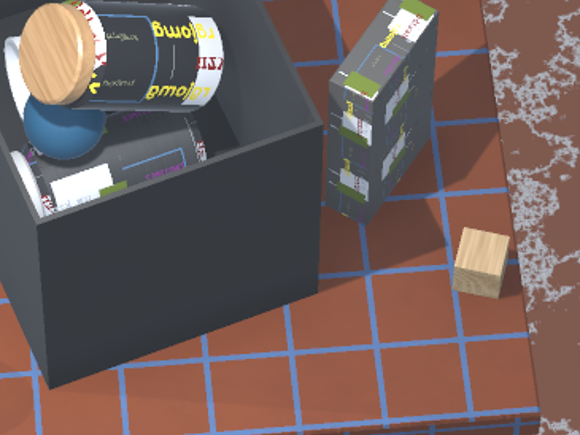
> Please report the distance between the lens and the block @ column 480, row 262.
2.91 m
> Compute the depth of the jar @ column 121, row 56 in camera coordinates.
2.82 m
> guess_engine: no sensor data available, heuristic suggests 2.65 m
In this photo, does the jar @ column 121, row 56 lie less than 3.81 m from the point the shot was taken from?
Yes
